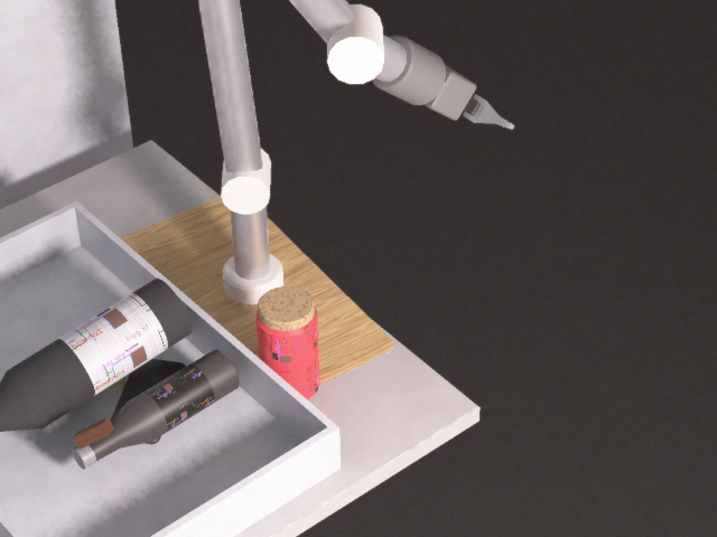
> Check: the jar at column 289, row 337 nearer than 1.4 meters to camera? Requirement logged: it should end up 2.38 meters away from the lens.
No.
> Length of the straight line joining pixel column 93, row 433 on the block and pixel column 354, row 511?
It comes to 1.24 meters.
